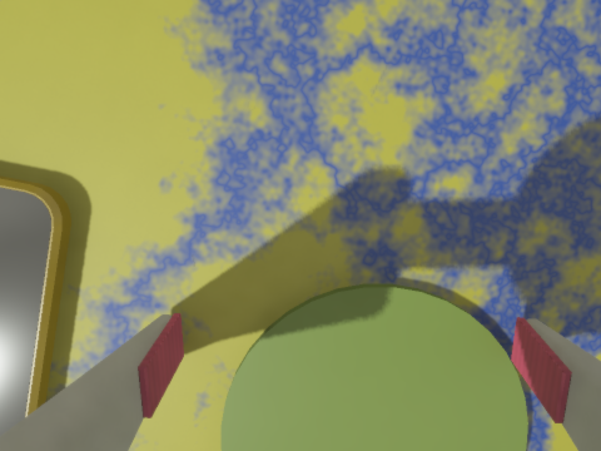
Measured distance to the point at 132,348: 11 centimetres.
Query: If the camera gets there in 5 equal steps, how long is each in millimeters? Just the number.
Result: 22
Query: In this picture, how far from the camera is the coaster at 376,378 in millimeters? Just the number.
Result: 133
